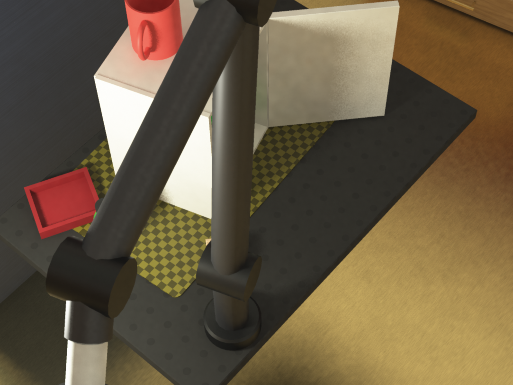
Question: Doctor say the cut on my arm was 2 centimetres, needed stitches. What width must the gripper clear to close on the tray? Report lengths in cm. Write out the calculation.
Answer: Distance from the camera ~ 184.5 cm
Endpoints: (32, 213), (95, 192)
Size in the image = sqrt((95 - 32)**2 + (213 - 192)**2) = 66 px
Focal length ~ 1040 px
Physical size = distance from the camera * size in the image / focal length = 184.5 * 66 / 1040 = 11.7 cm
